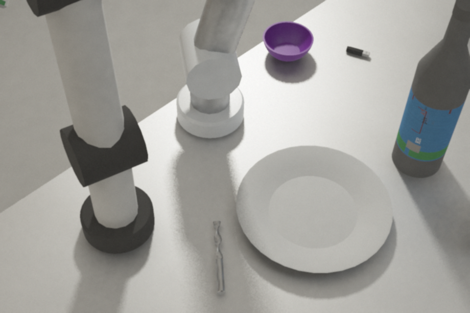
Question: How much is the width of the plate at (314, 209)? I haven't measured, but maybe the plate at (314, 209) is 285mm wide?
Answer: 223mm

